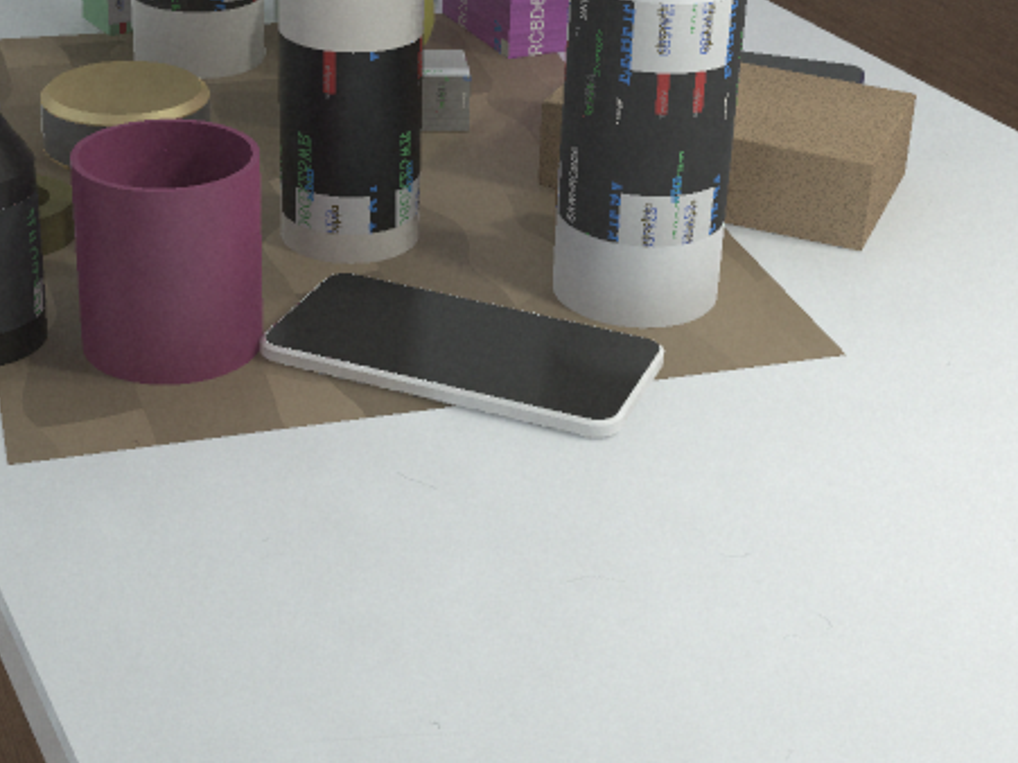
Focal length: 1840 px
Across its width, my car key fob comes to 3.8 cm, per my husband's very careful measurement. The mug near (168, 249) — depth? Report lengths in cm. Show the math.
True size ~ 7.2 cm
Opposite edges: (78, 255), (261, 248)
Apparent size = sqrt((261 - 78)**2 + (255 - 248)**2) = 183 px
Depth = focal length * true size / apparent size = 1840 * 7.2 / 183 = 72.4 cm
